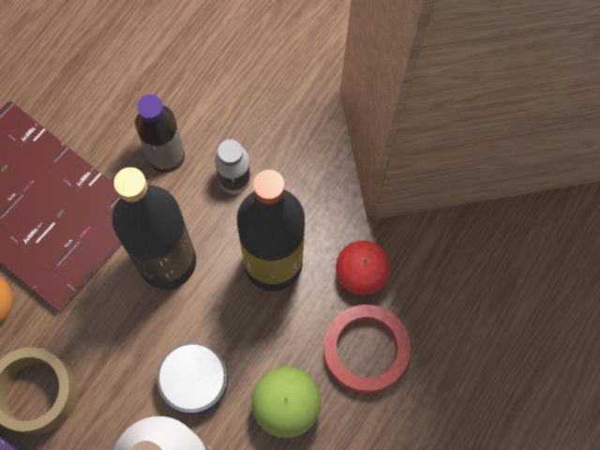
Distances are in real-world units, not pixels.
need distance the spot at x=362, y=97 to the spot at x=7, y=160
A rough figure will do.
About 19 in.
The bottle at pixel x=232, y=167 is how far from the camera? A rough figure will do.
Its depth is about 46 in.
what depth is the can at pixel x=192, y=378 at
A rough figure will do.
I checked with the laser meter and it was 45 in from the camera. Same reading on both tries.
The camera is 45 in from the can at pixel x=192, y=378.
